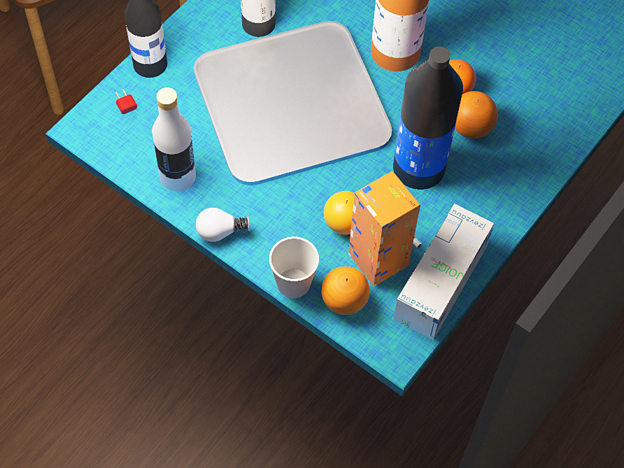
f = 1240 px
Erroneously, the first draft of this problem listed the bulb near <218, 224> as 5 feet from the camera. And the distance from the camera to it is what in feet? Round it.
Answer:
6
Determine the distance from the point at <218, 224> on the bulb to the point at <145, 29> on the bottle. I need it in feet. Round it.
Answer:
1
